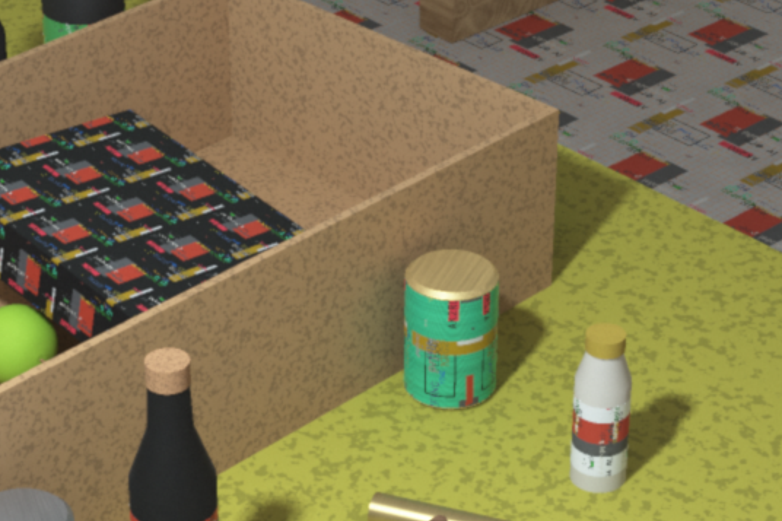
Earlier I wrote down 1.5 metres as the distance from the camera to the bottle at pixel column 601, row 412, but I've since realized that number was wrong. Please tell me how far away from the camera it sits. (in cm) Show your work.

Actual size ~ 4.1 cm
Opposite edges: (574, 406), (630, 409)
Size in pixels = sqrt((630 - 574)**2 + (409 - 406)**2) = 56 px
Focal length ~ 2570 px
Distance = focal length * actual size / size in pixels = 2570 * 4.1 / 56 = 188.2 cm
